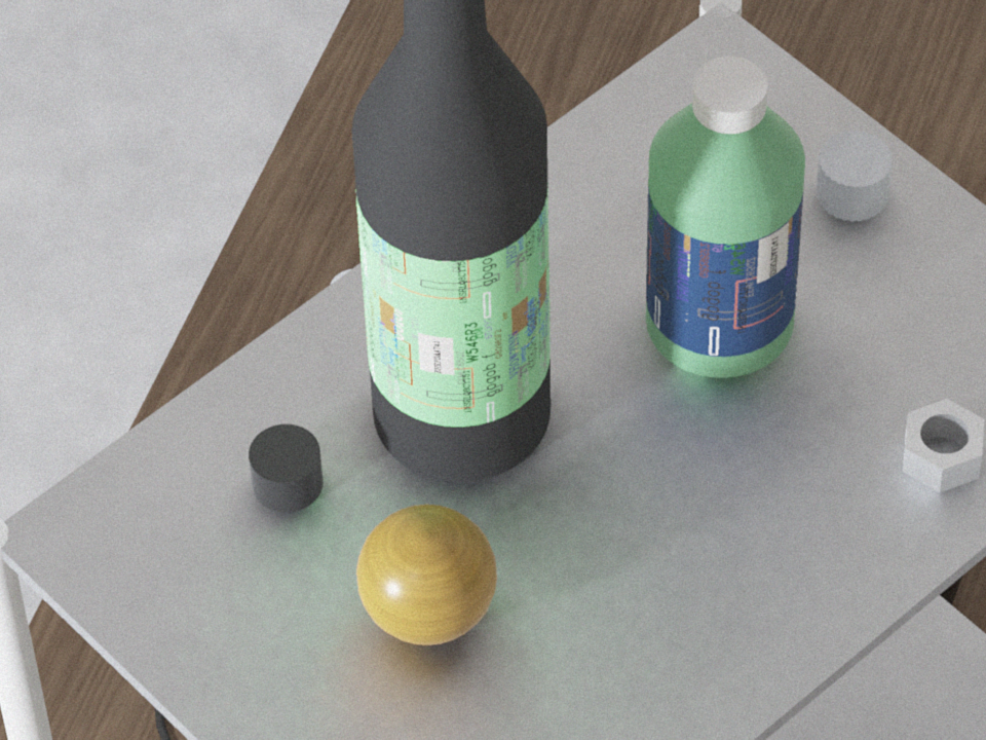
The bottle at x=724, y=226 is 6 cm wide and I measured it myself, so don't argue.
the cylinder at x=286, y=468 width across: 3 cm
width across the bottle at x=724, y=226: 6 cm
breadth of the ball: 5 cm
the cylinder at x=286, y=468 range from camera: 156 cm
